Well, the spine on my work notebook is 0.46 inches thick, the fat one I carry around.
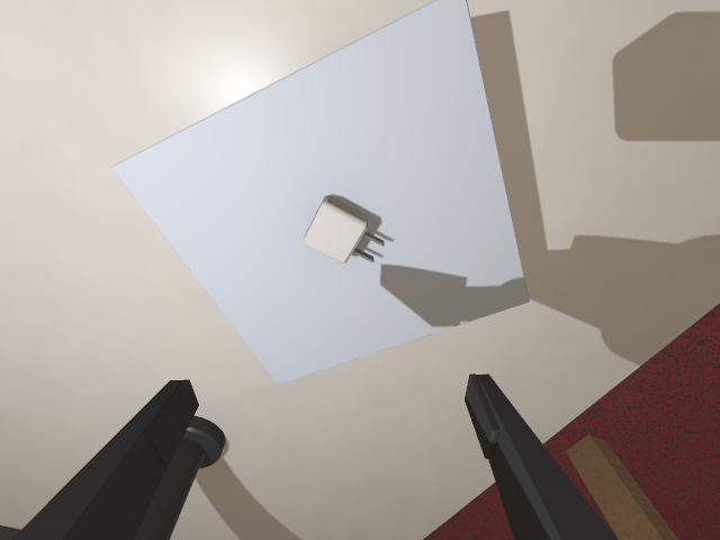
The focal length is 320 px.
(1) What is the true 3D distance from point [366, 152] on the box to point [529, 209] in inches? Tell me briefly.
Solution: They're about 7.5 inches apart.
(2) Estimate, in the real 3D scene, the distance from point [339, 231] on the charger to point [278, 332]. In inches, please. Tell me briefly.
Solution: About 4.1 inches, straight-line.
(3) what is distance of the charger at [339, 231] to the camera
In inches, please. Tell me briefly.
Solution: I'd say 7.3 inches.
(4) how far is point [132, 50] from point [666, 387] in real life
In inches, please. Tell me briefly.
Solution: Roughly 82.5 inches in a straight line.
